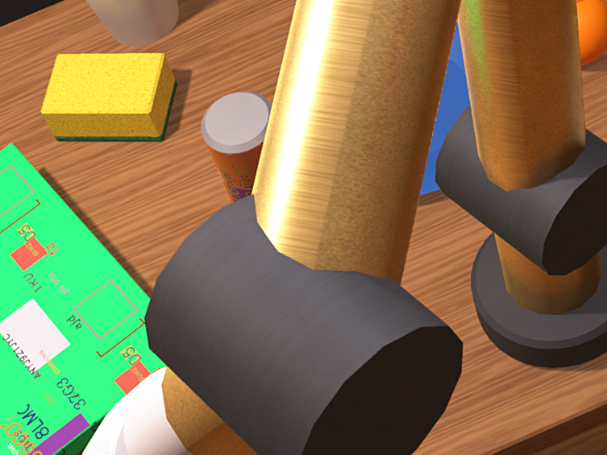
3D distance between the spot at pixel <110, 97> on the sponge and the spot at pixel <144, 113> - 3.4 cm.
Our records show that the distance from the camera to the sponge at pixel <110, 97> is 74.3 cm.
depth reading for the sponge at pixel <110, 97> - 74.3 cm.
